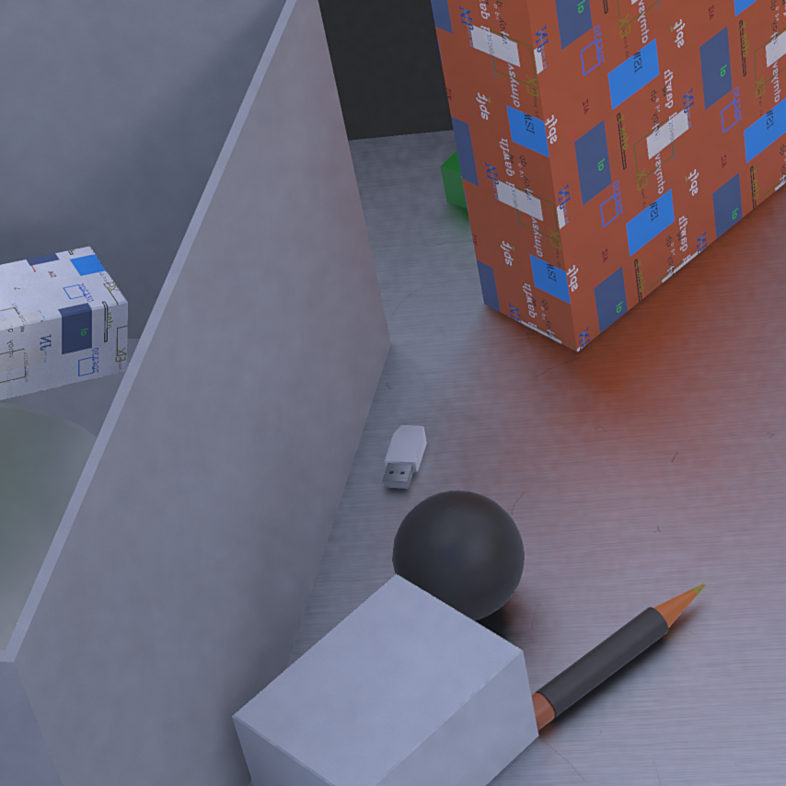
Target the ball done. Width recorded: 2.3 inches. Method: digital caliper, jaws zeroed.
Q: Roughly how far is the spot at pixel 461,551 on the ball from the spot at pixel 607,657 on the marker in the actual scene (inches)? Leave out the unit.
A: 3.1
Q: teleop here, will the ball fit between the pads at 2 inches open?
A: No
